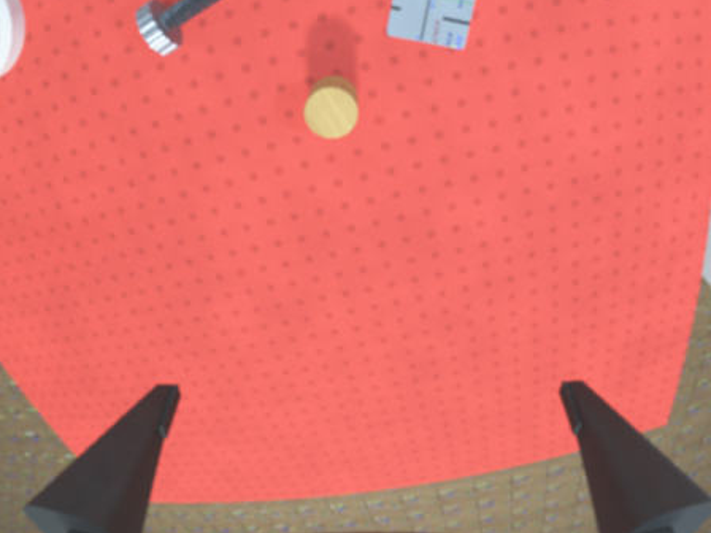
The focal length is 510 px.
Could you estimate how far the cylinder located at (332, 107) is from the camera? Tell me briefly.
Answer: The cylinder located at (332, 107) has a depth from the camera of 0.307 m.
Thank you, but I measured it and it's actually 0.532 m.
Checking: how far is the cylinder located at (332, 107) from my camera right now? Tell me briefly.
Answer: The z-distance from the camera to the cylinder located at (332, 107) is 0.532 m.
